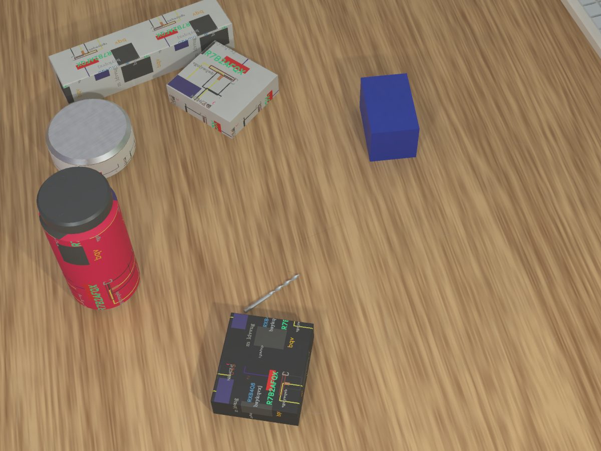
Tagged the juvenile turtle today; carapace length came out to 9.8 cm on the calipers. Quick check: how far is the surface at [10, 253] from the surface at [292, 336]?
29 cm

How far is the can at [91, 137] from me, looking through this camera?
93.8 cm

